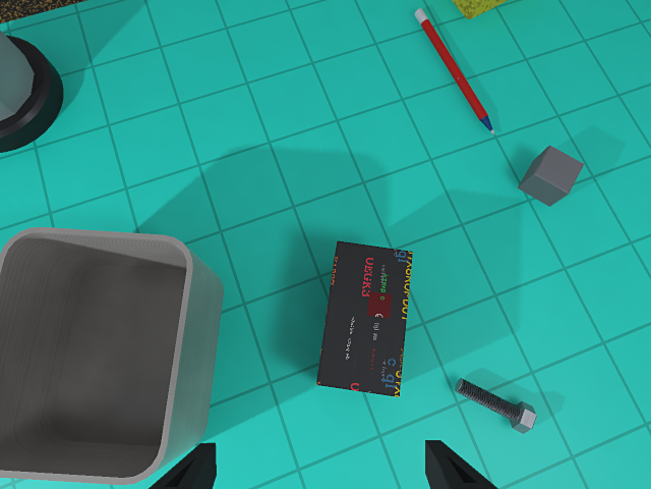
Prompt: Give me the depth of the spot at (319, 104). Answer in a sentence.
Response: Along the camera's viewing axis, the spot at (319, 104) is 0.342 m out.

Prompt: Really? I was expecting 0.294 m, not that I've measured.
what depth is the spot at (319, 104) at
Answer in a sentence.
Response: The depth of the spot at (319, 104) is 0.342 m.

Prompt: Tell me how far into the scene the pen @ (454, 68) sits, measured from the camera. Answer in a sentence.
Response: The camera sees the pen @ (454, 68) at a depth of 0.345 m.

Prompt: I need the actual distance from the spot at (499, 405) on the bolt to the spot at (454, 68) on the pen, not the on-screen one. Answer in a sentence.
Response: The 3D distance between the spot at (499, 405) on the bolt and the spot at (454, 68) on the pen comes to 0.249 m.

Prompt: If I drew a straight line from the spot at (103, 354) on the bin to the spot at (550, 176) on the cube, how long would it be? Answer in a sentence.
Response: Measured in 3D, the distance from the spot at (103, 354) on the bin to the spot at (550, 176) on the cube is 0.322 m.

